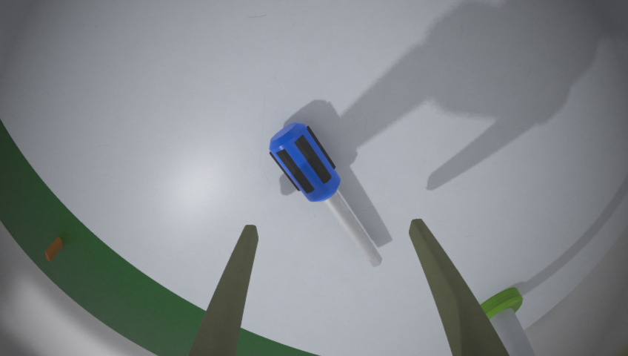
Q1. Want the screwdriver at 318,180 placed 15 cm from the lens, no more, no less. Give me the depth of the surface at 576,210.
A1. 16 cm

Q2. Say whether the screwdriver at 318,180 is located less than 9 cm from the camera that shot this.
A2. no

